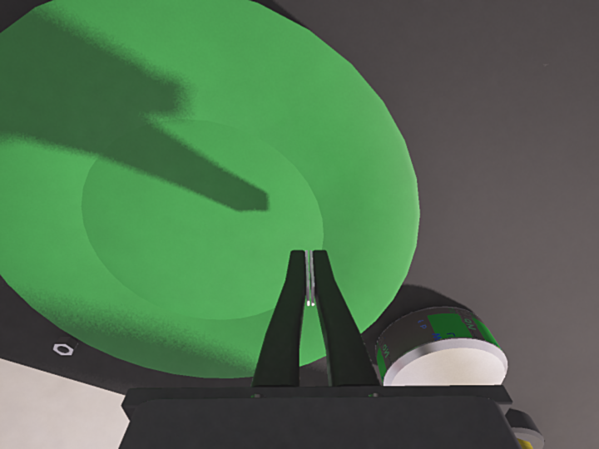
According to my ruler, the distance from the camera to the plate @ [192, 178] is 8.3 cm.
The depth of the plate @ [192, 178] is 8.3 cm.
